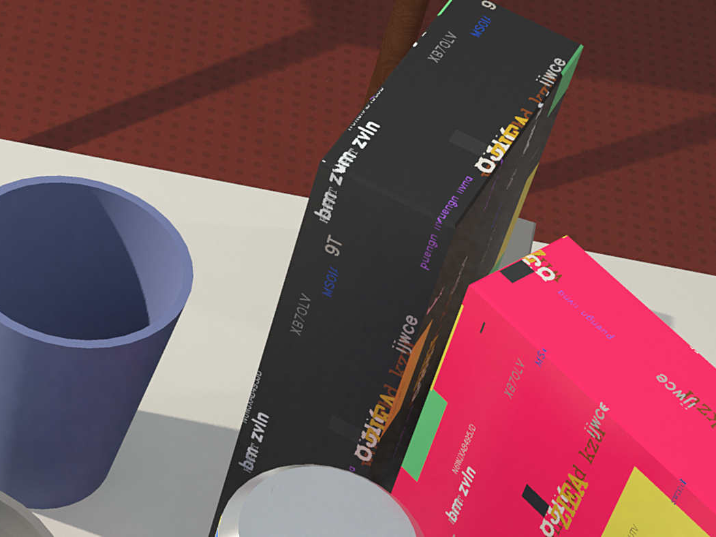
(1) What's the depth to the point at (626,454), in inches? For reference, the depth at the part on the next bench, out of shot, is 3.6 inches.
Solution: 22.7
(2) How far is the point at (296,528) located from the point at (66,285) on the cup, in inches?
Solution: 7.4
